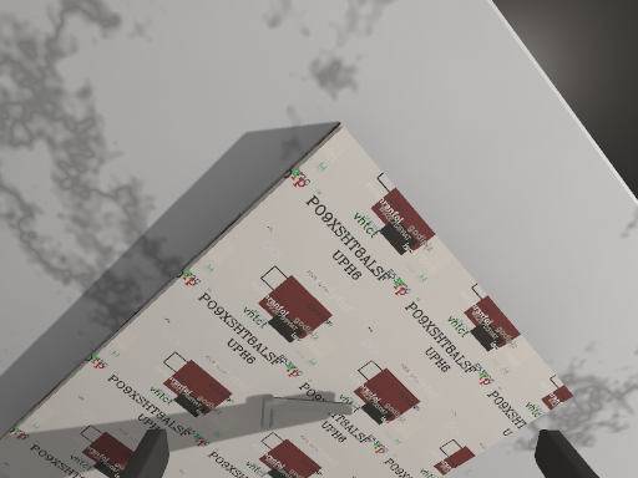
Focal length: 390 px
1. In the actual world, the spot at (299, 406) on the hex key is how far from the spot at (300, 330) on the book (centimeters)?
Between the spot at (299, 406) on the hex key and the spot at (300, 330) on the book, the distance is 3.1 cm.
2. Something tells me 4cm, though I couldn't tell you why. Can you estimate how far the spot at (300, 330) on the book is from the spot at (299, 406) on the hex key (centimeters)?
Taking depth into account, the spot at (299, 406) on the hex key and the spot at (300, 330) on the book are 3.1 cm apart.
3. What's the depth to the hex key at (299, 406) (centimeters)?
Seen from the camera, the hex key at (299, 406) lies at a depth of 14.6 cm.
